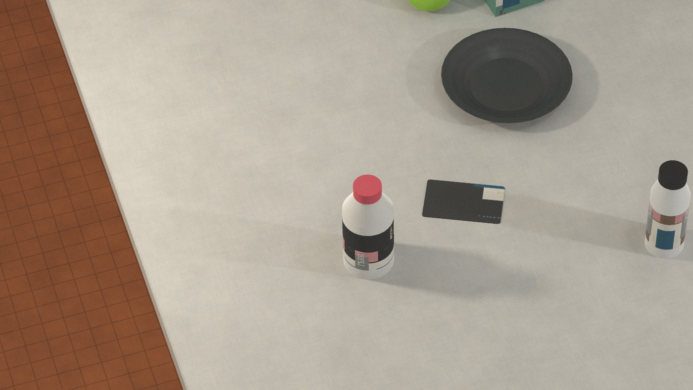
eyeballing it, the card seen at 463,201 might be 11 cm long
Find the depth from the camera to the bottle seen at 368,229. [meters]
2.52 m

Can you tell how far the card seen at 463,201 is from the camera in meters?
2.65 m

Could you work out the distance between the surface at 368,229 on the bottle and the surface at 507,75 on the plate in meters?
0.34 m

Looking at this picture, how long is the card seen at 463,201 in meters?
0.09 m

